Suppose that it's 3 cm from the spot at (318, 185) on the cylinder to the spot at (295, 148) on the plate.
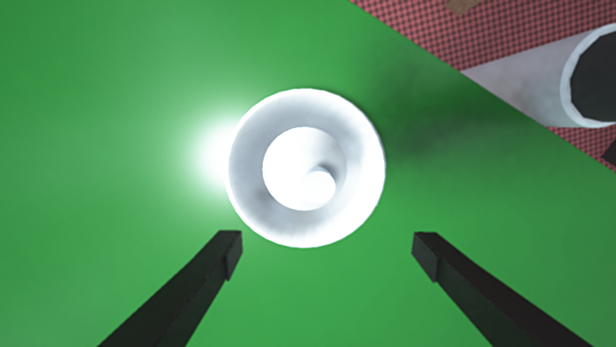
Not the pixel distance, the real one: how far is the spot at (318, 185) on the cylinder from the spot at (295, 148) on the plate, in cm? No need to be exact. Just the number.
3
